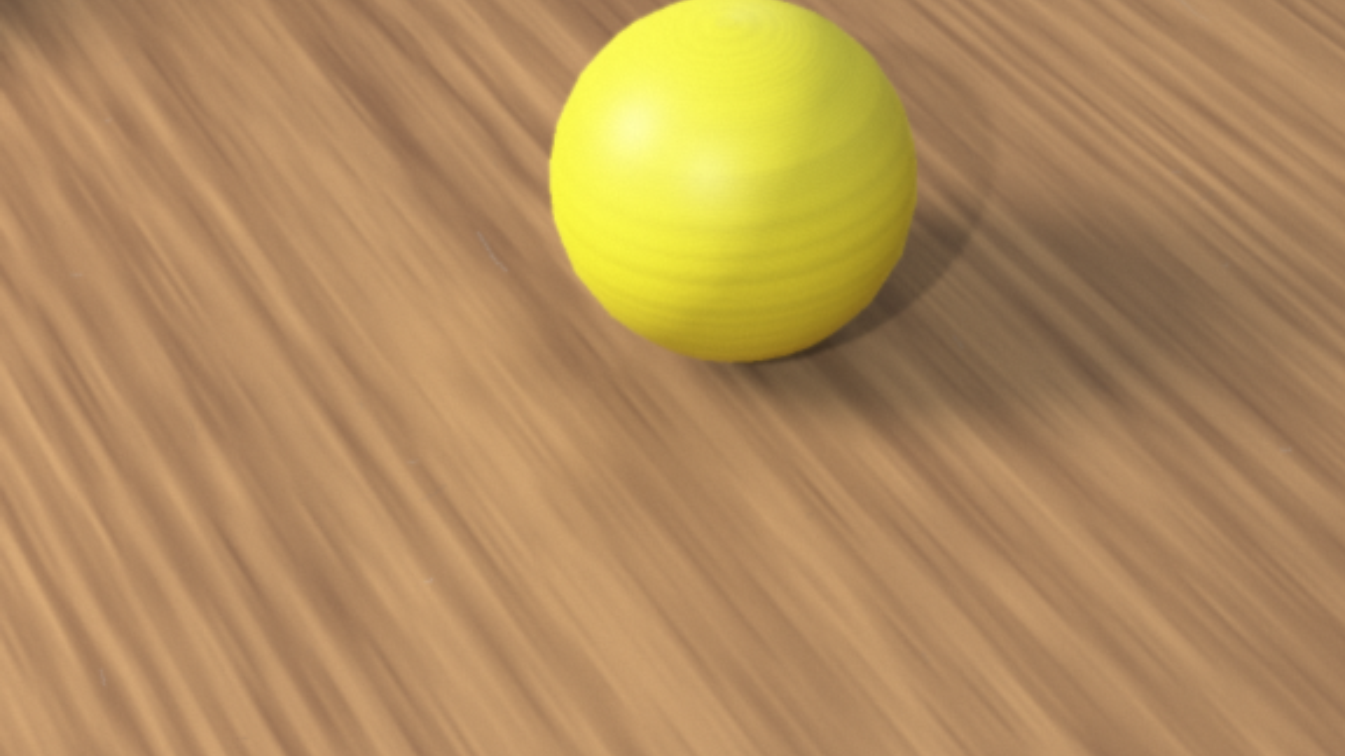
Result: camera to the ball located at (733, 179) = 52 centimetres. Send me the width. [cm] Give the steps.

Distance from the camera ≈ 52.0 cm (your figure)
Edges: (605, 49), (863, 307)
Size in pixels = sqrt((863 - 605)^2 + (307 - 49)^2) = 365 px
Focal length ≈ 2900 px
Actual size = distance from the camera * size in pixels / focal length = 52.0 * 365 / 2900 = 6.5 cm
